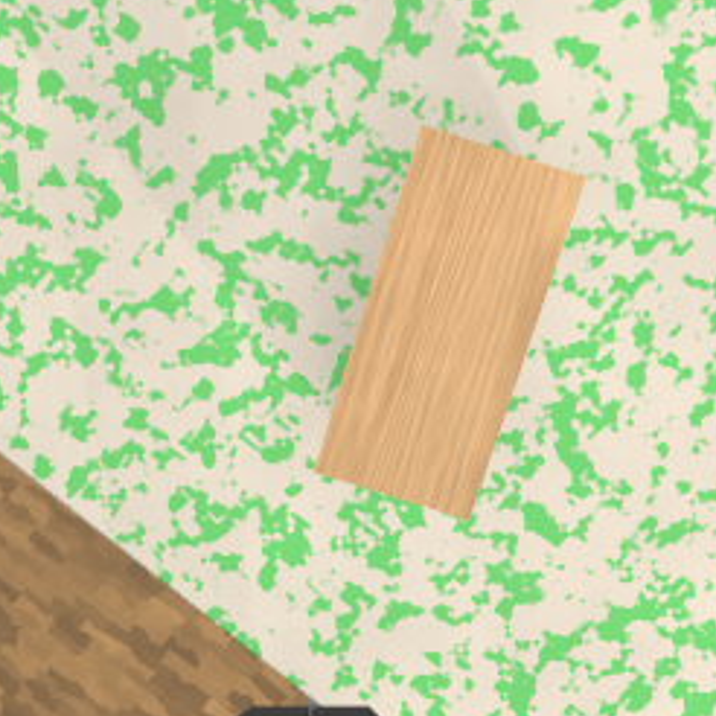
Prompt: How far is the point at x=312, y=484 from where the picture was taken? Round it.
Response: Somewhere near 36 centimeters.

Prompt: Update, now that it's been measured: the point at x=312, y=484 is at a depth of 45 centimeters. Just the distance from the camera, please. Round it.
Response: The answer is 45 centimeters.

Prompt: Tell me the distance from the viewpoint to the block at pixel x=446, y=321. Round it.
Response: 33 centimeters from the camera.

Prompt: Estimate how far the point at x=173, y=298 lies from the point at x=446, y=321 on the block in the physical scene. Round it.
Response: 17 centimeters

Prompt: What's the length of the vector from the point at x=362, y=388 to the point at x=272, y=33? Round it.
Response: I get 20 centimeters.

